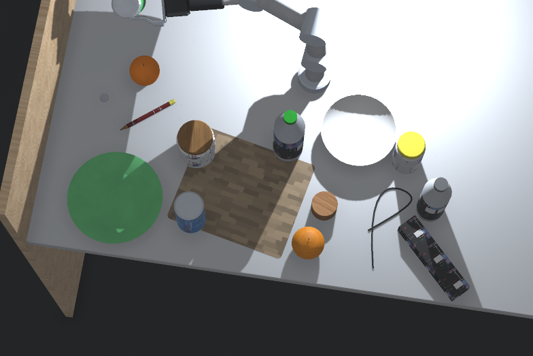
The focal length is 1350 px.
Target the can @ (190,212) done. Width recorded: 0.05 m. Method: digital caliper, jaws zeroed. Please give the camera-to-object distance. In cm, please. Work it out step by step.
True size ~ 5.0 cm (your figure)
Edge pixels: (175, 214), (203, 210)
Apparent size = sqrt((203 - 175)**2 + (214 - 210)**2) = 28 px
Depth = focal length * true size / apparent size = 1350 * 5.0 / 28 = 241.1 cm
